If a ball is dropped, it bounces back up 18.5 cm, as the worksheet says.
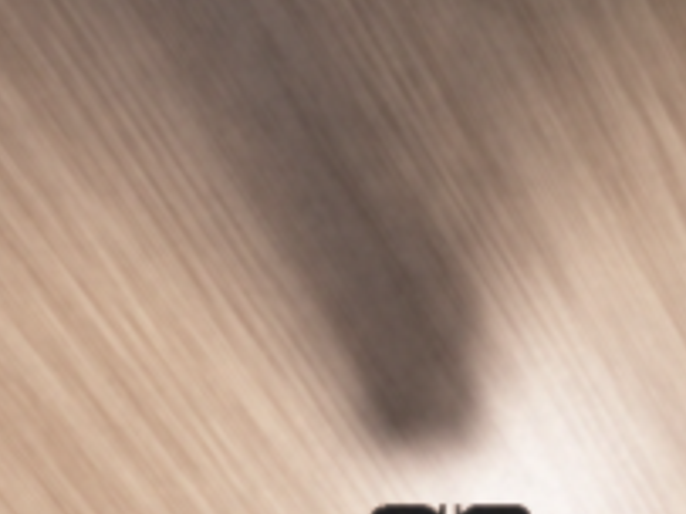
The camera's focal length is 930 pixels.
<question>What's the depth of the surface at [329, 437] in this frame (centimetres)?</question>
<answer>The camera is separated from the surface at [329, 437] by 13 centimetres.</answer>
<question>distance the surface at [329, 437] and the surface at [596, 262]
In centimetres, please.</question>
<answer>Measured point to point, the surface at [329, 437] and the surface at [596, 262] are 4.4 centimetres apart.</answer>
